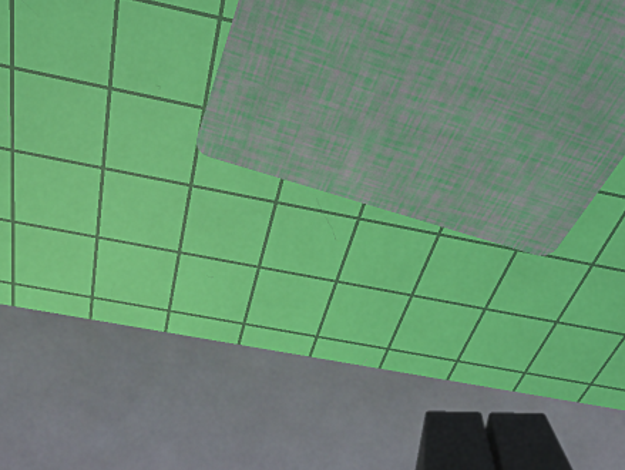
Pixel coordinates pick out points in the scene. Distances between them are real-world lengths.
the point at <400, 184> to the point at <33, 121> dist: 21cm
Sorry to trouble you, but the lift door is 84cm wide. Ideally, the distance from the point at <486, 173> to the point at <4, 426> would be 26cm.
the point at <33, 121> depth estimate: 39cm
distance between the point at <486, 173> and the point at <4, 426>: 47cm
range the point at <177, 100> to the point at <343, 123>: 9cm
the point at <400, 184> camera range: 42cm
